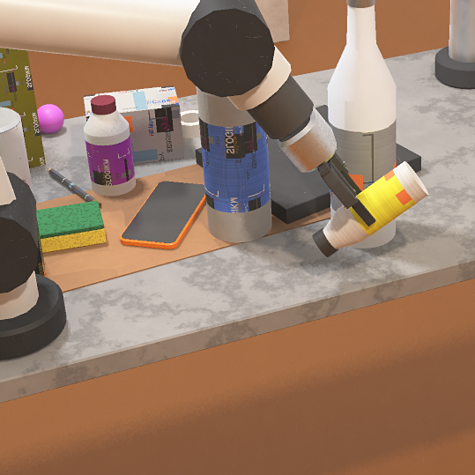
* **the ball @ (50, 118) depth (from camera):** 1.65 m.
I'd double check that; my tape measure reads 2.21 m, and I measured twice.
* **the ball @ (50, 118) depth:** 2.21 m.
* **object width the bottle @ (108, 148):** 0.07 m.
